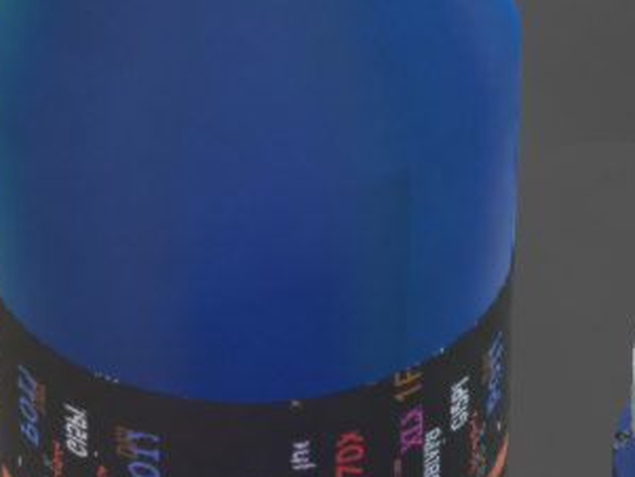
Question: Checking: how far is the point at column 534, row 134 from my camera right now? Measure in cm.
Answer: About 102.4 centimeters.

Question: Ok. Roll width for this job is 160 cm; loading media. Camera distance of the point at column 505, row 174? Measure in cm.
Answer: About 74.3 centimeters.

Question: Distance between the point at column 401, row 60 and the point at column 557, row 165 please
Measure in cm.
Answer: About 30.5 centimeters.

